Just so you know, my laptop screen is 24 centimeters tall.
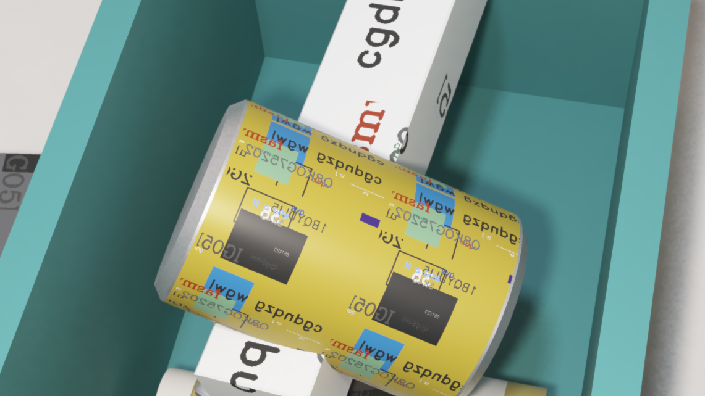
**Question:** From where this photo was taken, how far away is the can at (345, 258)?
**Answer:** 46.2 centimeters

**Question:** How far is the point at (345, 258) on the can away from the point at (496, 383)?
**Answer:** 11.1 centimeters

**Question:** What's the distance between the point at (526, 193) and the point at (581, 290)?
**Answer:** 5.4 centimeters

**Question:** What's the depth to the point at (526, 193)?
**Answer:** 65.2 centimeters

